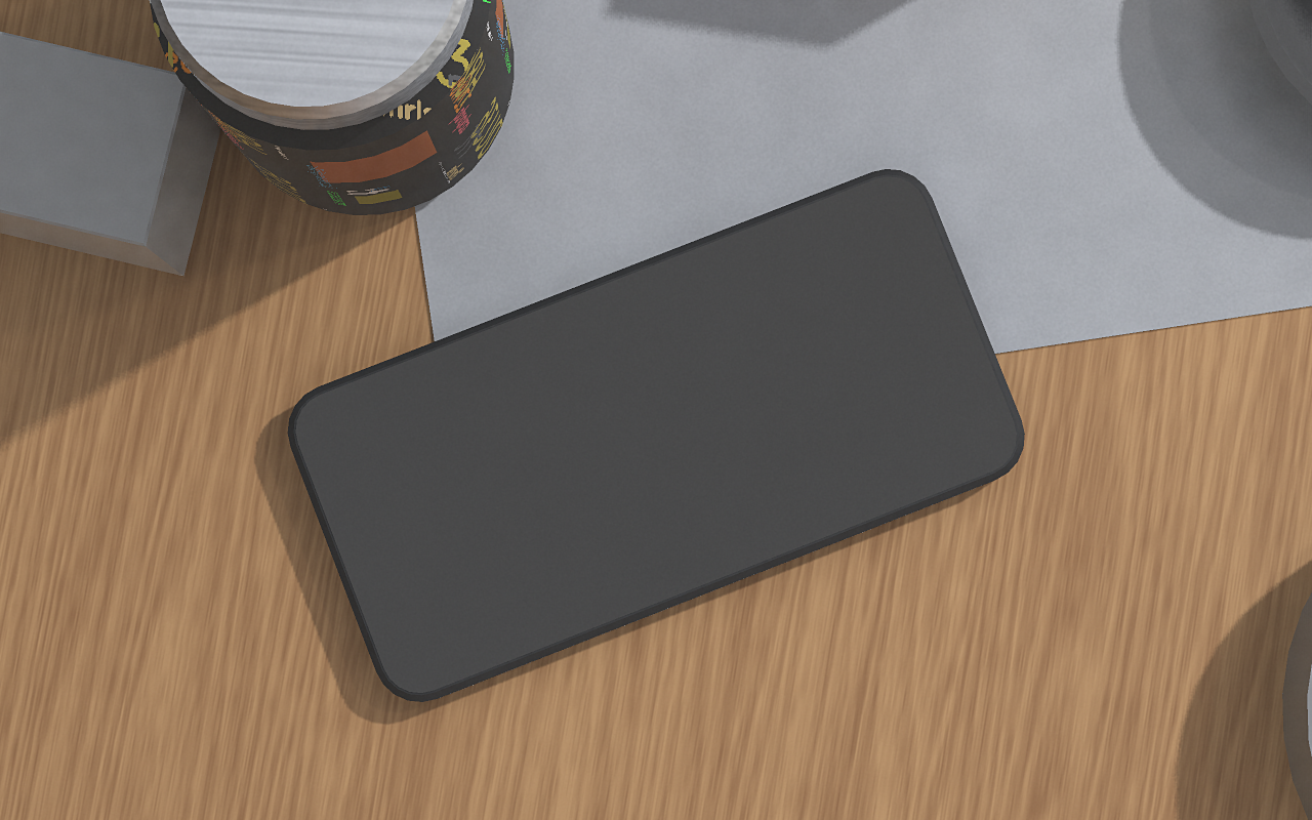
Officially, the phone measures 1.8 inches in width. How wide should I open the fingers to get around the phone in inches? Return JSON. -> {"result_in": 1.8}
